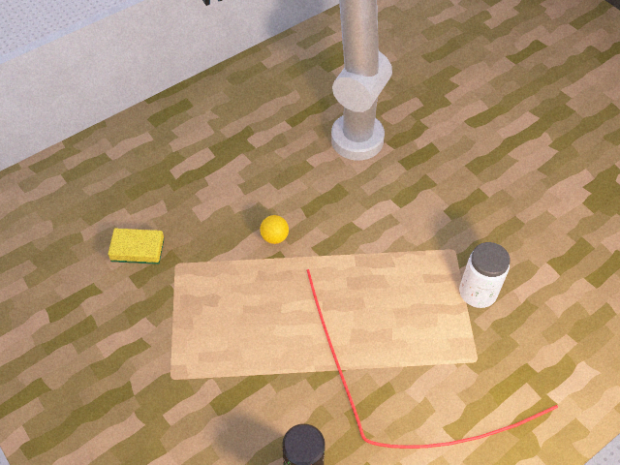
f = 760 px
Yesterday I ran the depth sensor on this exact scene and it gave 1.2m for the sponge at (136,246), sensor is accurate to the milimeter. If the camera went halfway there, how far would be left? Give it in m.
0.6m
